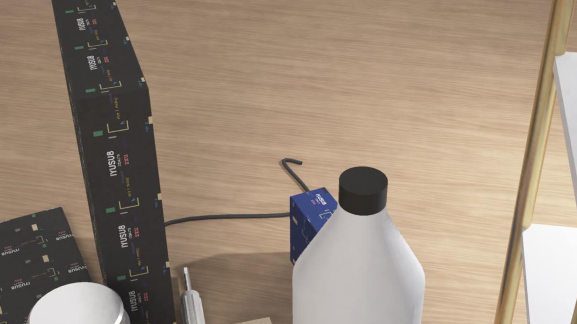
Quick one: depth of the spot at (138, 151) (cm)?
65.7 cm
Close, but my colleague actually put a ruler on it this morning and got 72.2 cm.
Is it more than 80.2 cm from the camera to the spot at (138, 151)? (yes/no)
No
